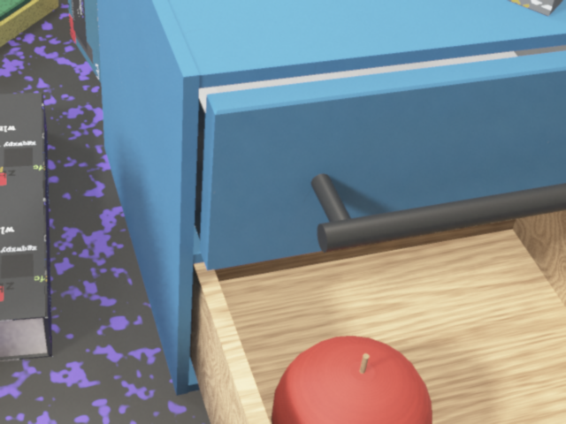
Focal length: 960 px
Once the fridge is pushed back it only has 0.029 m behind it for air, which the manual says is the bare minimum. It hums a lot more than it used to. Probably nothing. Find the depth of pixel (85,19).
I'd say 0.632 m.
